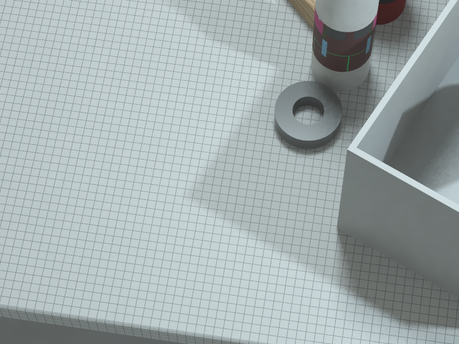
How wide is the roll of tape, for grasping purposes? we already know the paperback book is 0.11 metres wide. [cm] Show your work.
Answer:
Distance ≈ 138.4 cm
Opposite edges: (275, 112), (341, 117)
Apparent size = √((341 − 275)² + (117 − 112)²) = 66 px
Focal length ≈ 1380 px
Physical size = distance × apparent size ÷ focal length = 138.4 × 66 ÷ 1380 = 6.6 cm
